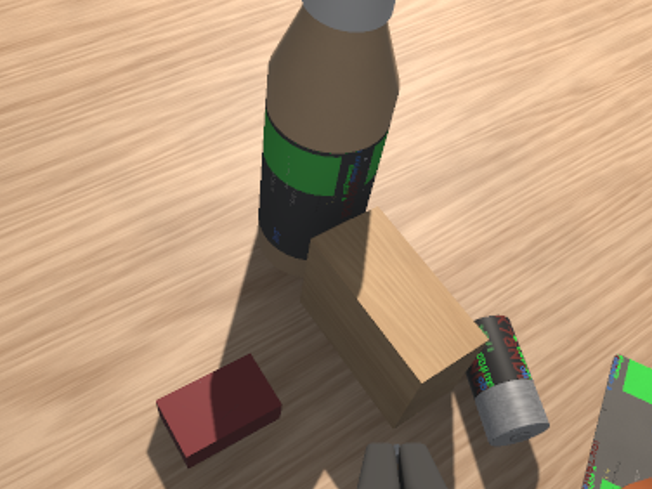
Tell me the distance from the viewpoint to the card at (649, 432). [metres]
0.296 m
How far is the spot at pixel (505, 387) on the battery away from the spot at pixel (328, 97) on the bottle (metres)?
0.135 m
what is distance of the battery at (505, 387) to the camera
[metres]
0.274 m
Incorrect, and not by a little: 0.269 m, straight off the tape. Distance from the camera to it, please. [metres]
0.269 m
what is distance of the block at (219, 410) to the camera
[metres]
0.26 m
